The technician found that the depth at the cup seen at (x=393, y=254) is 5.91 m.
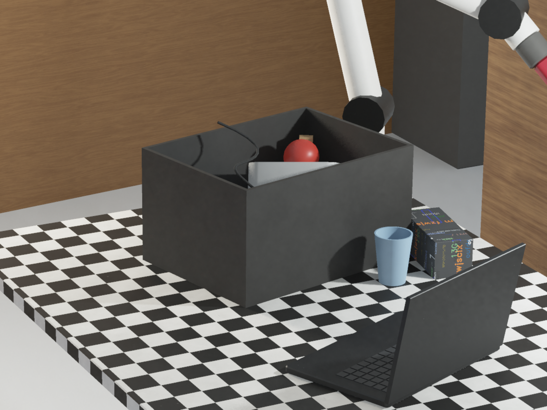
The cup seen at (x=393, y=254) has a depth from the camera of 5.91 m.
